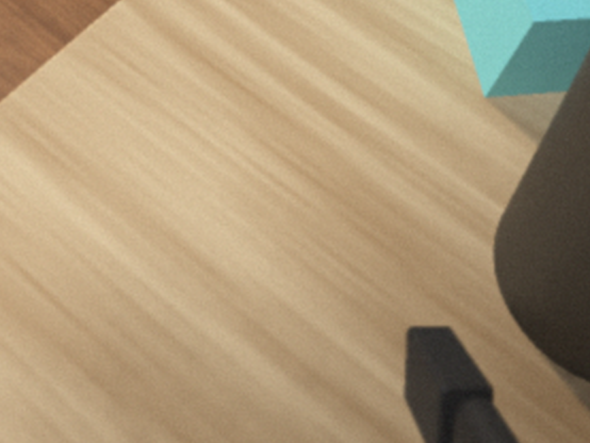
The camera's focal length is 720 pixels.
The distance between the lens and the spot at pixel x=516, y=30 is 0.195 m.
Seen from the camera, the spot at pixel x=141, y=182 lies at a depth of 0.197 m.
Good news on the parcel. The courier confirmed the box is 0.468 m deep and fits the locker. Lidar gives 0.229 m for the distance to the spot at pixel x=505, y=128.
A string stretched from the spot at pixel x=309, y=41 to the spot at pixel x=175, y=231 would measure 0.079 m.
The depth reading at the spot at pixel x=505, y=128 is 0.229 m.
